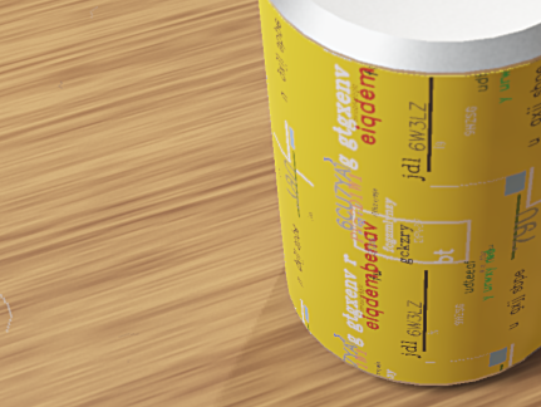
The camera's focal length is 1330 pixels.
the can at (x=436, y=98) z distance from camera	0.25 metres
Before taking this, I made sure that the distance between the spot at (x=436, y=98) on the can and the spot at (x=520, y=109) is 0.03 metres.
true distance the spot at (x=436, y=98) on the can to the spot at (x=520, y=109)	0.03 metres
